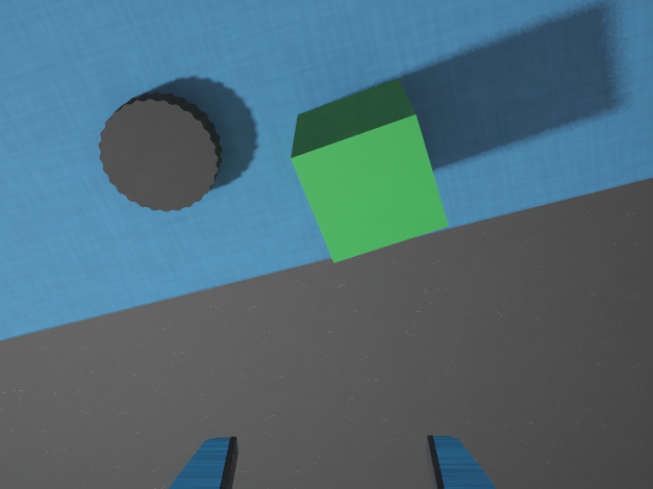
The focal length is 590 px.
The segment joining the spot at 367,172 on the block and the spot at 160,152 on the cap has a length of 9.3 cm.
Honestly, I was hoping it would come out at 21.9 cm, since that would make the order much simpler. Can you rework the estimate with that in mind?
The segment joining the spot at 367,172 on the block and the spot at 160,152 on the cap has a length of 9.3 cm.
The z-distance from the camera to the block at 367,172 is 20.3 cm.
